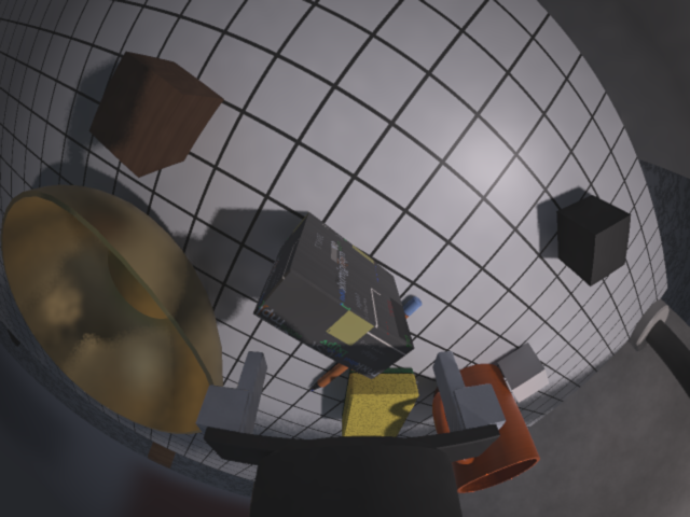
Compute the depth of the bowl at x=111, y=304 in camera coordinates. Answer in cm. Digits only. 18.5
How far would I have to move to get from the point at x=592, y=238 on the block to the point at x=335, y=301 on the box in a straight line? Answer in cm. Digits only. 16.5
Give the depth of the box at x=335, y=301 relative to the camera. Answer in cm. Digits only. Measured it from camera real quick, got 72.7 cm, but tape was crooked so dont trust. 10.8
